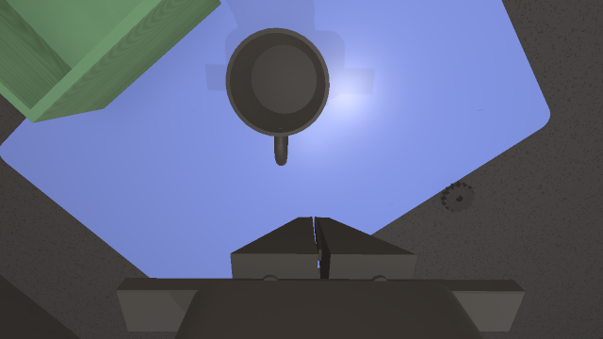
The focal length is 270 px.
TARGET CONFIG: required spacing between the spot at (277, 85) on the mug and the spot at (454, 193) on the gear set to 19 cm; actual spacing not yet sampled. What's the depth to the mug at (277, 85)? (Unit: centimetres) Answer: About 27.8 centimeters
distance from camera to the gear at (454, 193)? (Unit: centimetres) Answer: About 32.1 centimeters
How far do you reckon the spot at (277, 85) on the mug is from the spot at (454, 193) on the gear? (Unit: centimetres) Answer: About 24.3 centimeters
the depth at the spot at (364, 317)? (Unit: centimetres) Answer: About 6.7 centimeters
